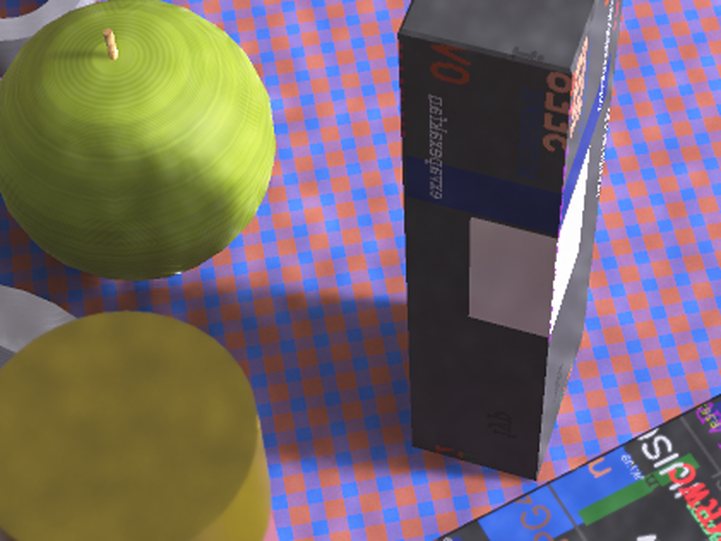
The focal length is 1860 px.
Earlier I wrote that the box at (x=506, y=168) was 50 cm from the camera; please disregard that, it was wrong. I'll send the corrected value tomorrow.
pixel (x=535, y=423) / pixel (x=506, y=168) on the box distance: 11 cm
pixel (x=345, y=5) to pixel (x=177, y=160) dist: 13 cm
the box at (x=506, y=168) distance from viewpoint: 40 cm
